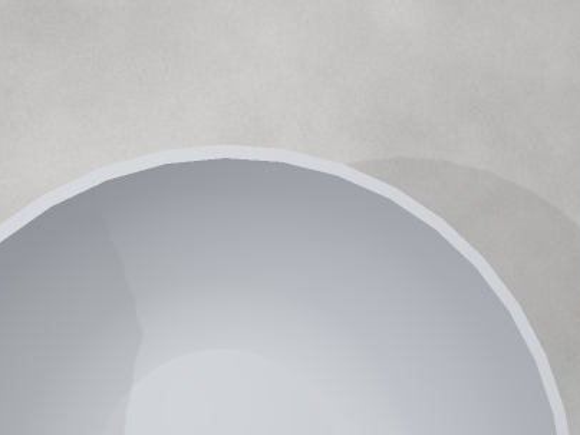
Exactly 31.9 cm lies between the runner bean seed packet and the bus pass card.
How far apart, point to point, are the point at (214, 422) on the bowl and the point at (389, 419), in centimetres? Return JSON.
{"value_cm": 4.7}
